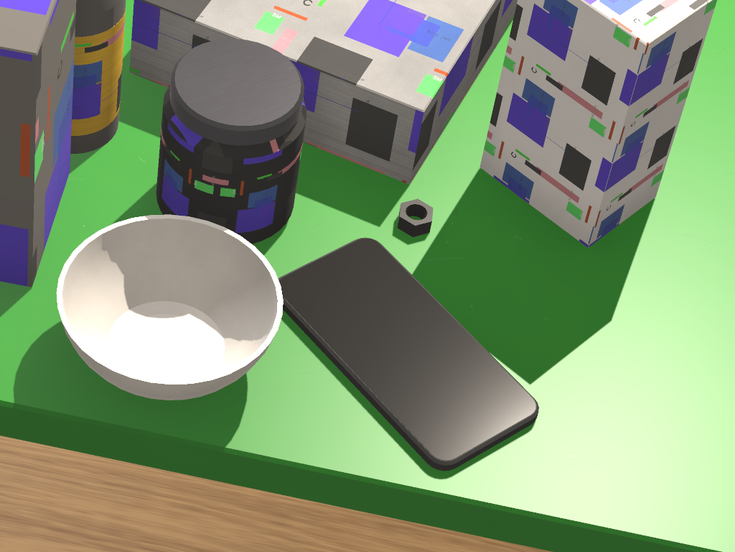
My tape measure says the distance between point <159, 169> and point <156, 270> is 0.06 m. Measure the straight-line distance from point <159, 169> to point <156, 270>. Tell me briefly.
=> Straight-line distance, point <159, 169> to point <156, 270>: 0.06 m.
